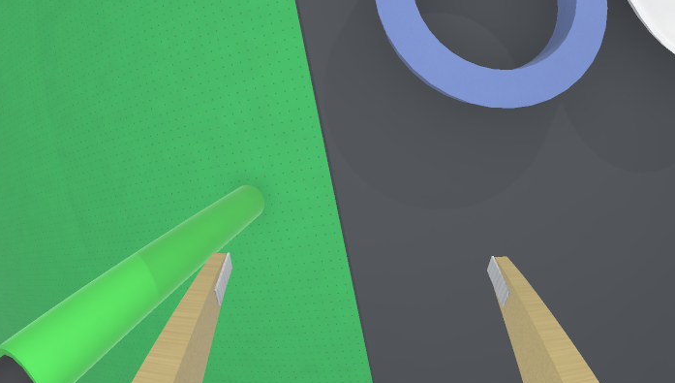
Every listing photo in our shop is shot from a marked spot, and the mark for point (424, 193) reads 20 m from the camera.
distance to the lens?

That 20 m doesn't fit this picture. I'd estimate 19.5cm.

